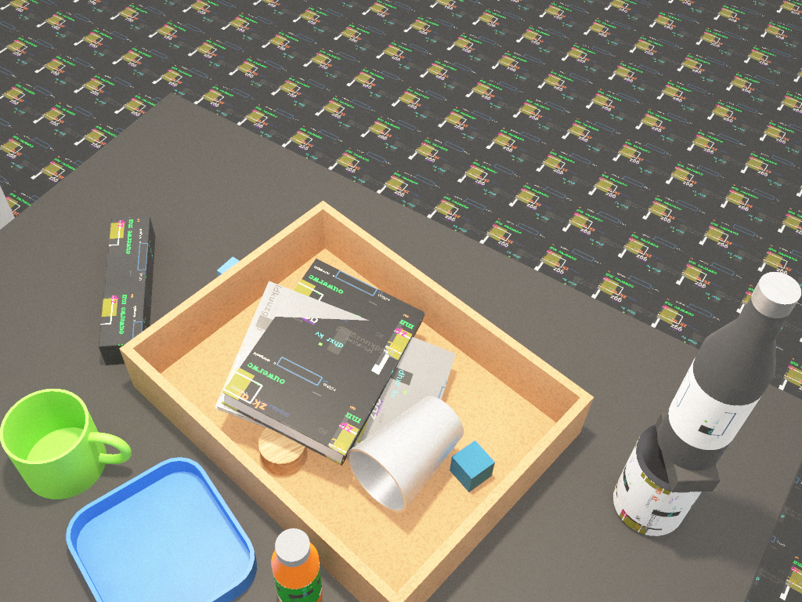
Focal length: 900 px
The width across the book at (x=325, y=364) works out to 5.5 inches.
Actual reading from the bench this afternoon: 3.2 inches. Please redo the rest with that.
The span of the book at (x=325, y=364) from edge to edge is 3.2 inches.
